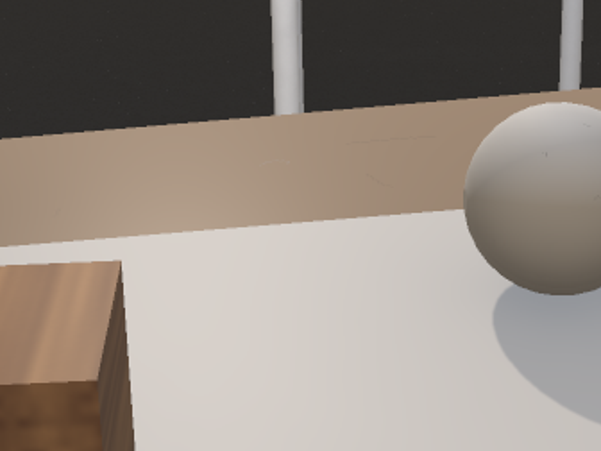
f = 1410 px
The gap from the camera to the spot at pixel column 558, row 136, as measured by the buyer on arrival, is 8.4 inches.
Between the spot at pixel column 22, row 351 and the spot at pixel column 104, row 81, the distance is 97.5 inches.
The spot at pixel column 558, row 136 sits 8.4 inches from the camera.
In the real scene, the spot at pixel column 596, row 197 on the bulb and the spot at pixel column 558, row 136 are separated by 0.4 inches, point to point.
